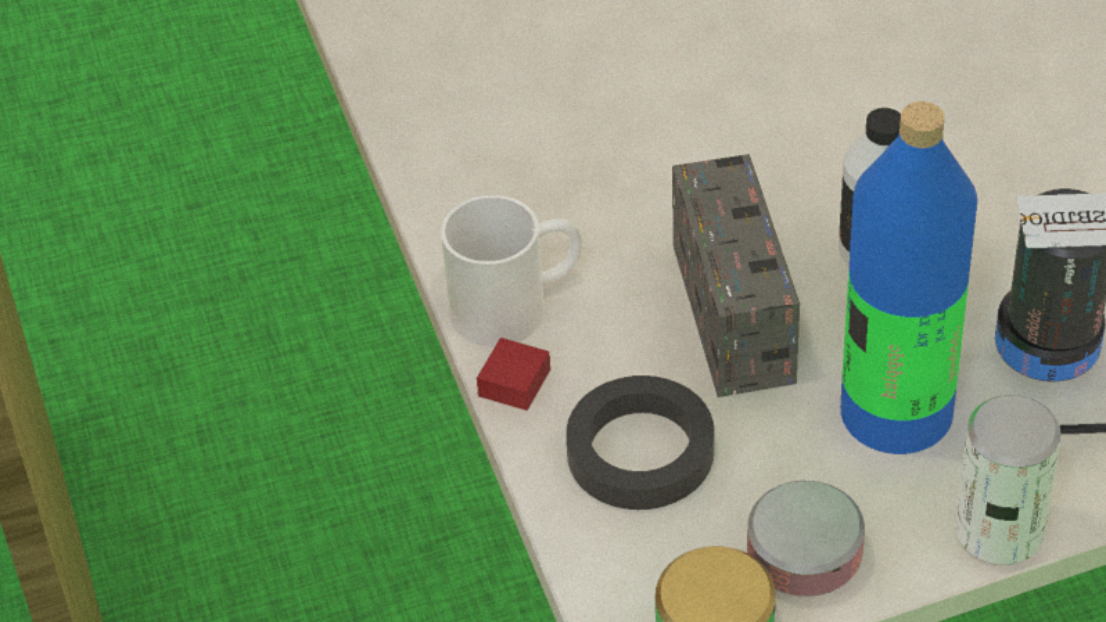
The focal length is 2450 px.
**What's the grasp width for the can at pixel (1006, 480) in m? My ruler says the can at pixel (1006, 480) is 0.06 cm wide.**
It looks closer to 0.06 m, so I'd double-check that 0.06 cm.

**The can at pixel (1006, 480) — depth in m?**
1.72 m, roughly.

